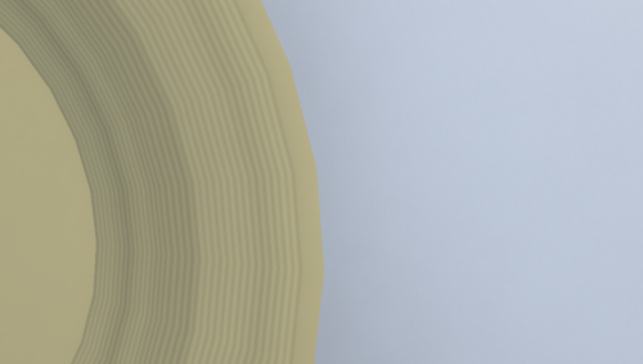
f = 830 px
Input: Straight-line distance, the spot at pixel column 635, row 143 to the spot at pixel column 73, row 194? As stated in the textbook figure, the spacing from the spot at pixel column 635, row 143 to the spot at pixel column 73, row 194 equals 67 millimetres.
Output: It comes to 67 millimetres.
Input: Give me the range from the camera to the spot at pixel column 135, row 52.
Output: That's 90 millimetres.
